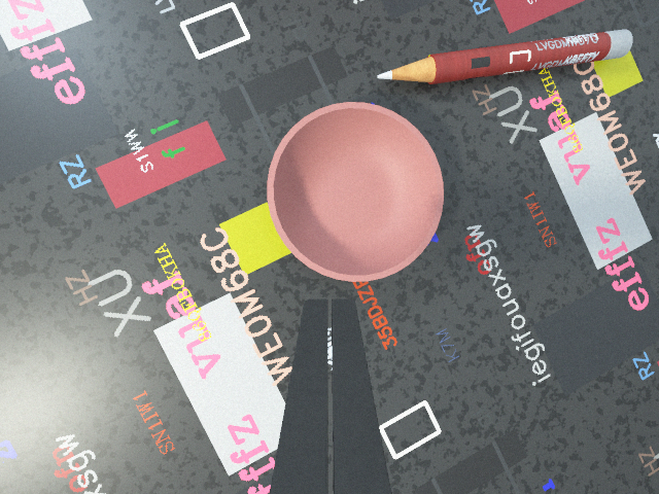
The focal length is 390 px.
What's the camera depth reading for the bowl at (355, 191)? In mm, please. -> 206 millimeters
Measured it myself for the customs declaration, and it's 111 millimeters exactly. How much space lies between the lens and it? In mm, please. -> 111 millimeters
